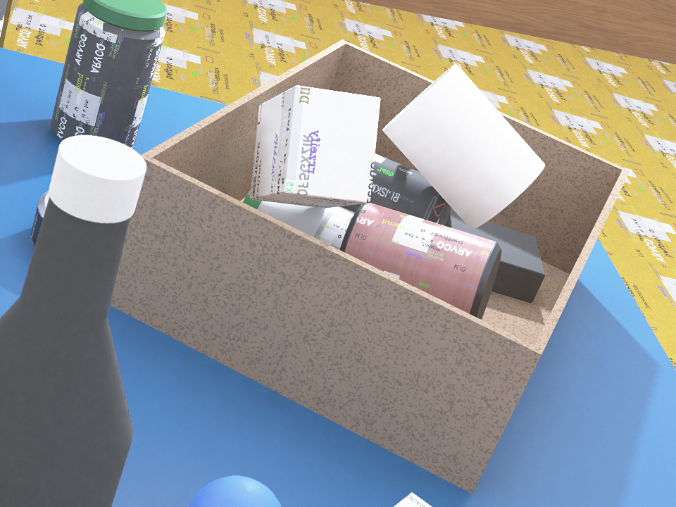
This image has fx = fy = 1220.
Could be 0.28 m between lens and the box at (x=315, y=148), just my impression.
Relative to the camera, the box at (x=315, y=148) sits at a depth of 0.857 m.
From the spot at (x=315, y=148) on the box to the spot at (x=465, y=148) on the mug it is 0.157 m.
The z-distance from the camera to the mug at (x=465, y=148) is 0.962 m.
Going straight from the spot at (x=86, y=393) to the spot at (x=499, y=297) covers 0.685 m.
